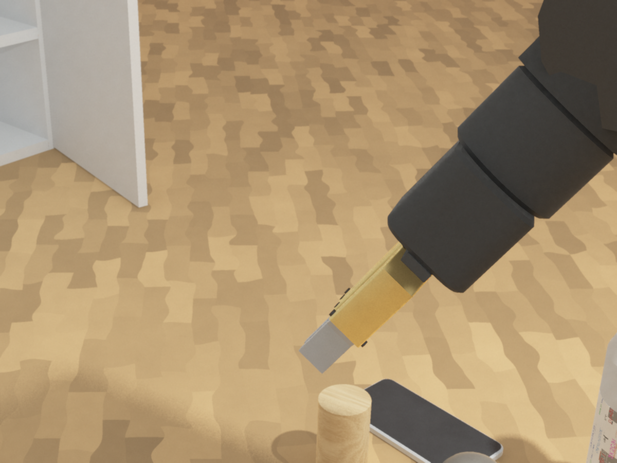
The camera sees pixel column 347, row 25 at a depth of 232.1 cm.
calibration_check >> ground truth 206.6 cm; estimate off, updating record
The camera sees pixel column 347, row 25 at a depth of 206.6 cm.
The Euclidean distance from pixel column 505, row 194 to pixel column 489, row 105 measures 4.4 cm.
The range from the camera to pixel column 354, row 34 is 200.6 cm.
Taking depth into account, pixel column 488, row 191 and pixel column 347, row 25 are 165.4 cm apart.
